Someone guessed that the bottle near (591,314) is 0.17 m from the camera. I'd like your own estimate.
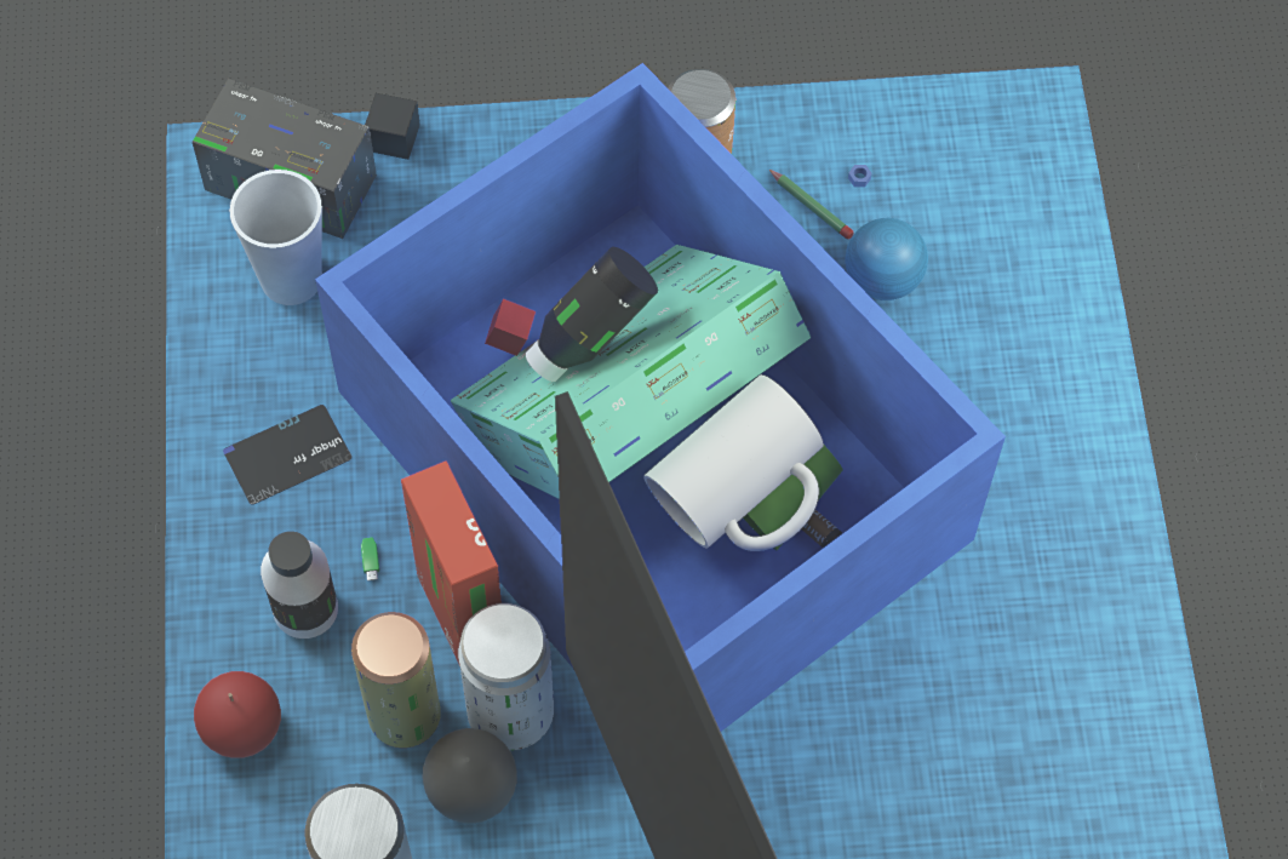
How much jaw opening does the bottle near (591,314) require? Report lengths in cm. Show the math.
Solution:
Distance from the camera ≈ 180.1 cm
Opposite edges: (564, 294), (611, 340)
Size in the image = sqrt((611 - 564)^2 + (340 - 294)^2) = 66 px
Focal length ≈ 2530 px
Actual size = distance from the camera * size in the image / focal length = 180.1 * 66 / 2530 = 4.7 cm
